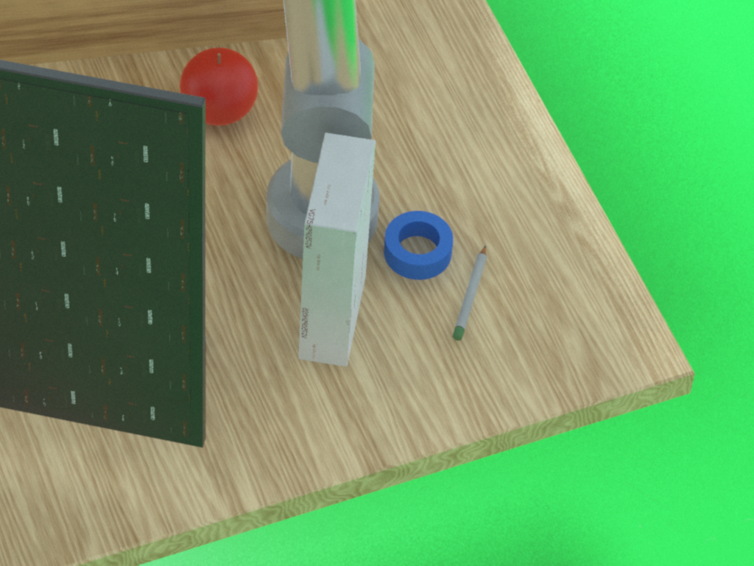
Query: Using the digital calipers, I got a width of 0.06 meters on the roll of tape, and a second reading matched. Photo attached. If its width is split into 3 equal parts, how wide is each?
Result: 0.02 meters
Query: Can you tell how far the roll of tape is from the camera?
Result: 2.53 meters
